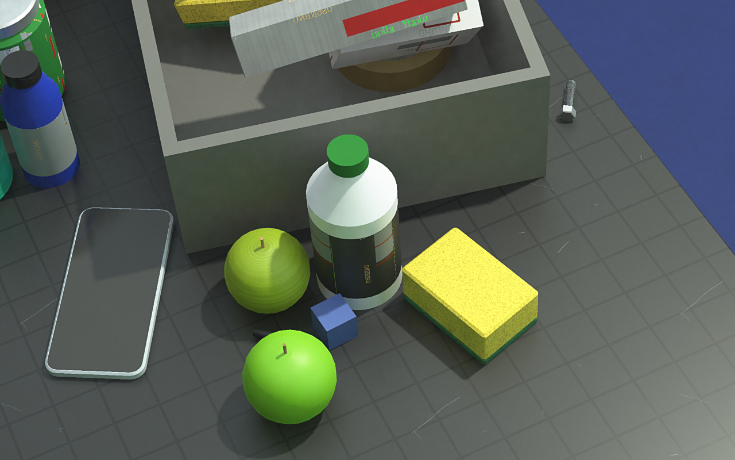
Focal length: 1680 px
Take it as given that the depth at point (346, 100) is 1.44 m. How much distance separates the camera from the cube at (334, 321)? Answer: 1.27 m from the camera.
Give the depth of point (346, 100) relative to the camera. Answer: 1.44 m from the camera.
